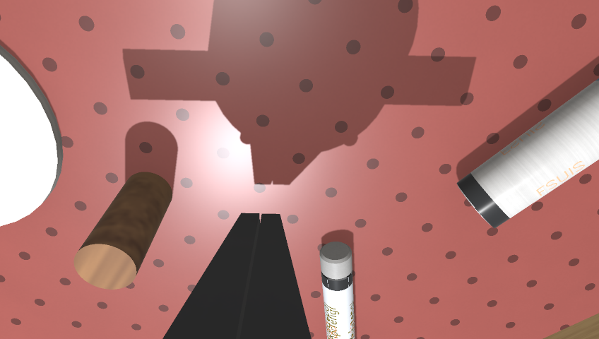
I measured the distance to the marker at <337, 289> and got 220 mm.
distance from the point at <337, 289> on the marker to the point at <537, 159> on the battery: 118 mm
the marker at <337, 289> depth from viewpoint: 220 mm
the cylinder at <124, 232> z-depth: 162 mm
